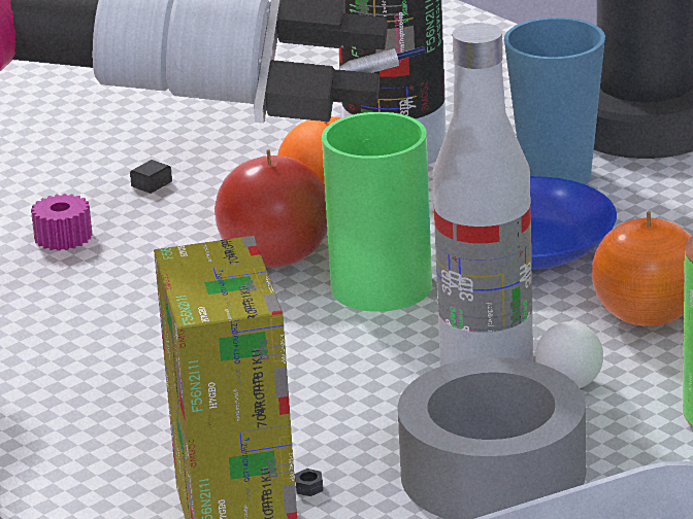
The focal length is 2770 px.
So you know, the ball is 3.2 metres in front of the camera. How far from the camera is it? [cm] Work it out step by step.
Distance ≈ 320.0 cm (given)
No estimate is needed, so the answer is 320.0 cm.
